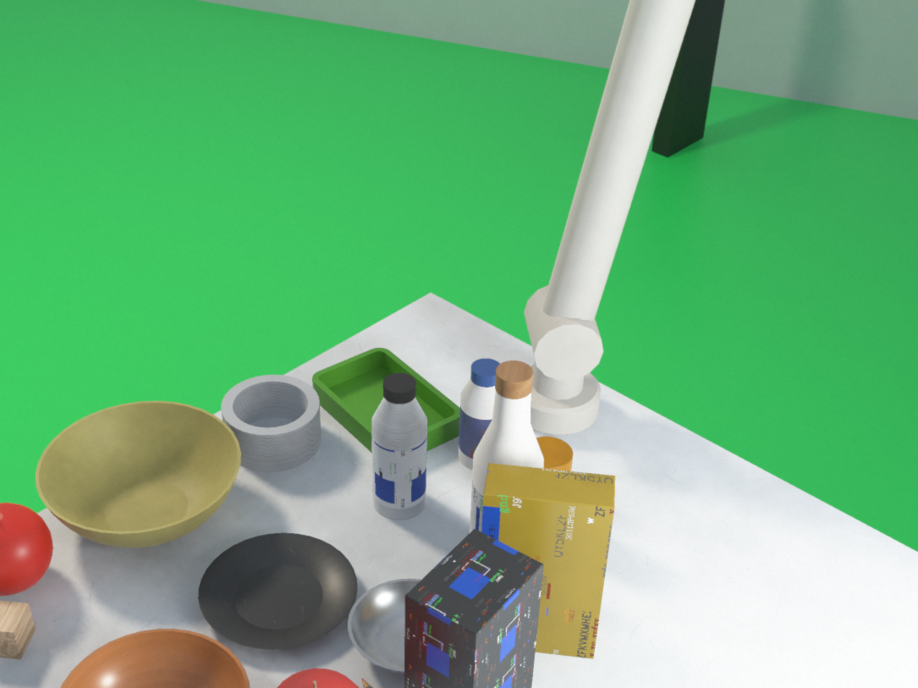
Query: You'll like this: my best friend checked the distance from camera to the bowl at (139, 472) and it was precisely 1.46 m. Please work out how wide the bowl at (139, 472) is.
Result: 0.216 m
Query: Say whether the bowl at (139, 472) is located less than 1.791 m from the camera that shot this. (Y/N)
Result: Y
